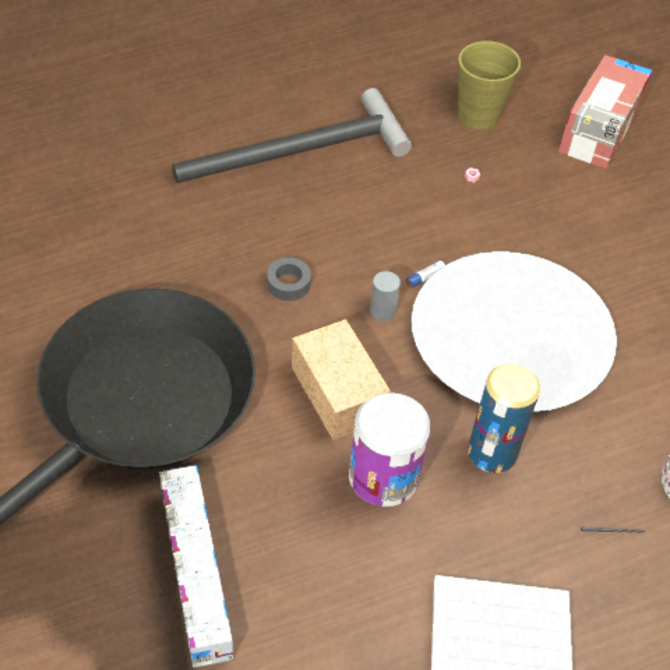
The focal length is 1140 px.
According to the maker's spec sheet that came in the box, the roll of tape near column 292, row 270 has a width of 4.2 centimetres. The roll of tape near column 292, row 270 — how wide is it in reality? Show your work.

True size = 4.2 cm (as stated)
So the width is 4.2 cm.
